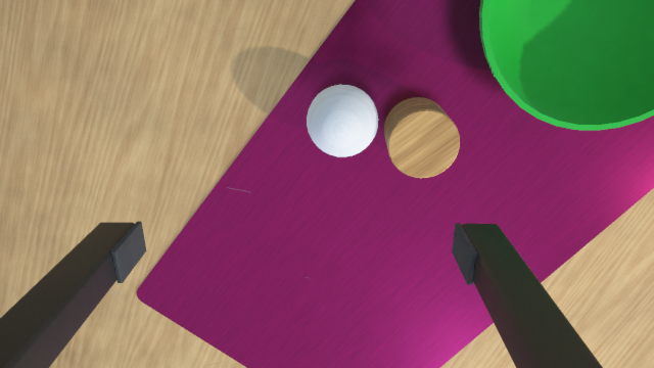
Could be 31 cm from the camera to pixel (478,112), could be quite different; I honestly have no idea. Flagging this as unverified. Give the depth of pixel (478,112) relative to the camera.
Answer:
Relative to the camera, pixel (478,112) sits at a depth of 28.9 cm.
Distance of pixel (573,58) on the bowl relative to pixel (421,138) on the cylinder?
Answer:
Measured in 3D, the distance from pixel (421,138) on the cylinder to pixel (573,58) on the bowl is 10.4 cm.
